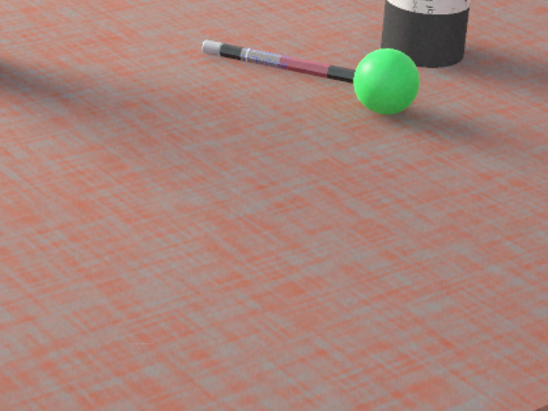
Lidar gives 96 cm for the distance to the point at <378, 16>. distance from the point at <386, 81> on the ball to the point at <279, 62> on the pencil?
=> 8.5 cm
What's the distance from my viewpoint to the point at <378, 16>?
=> 96 cm
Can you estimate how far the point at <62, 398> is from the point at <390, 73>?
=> 29.5 cm
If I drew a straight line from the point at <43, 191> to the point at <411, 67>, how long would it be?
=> 20.5 cm
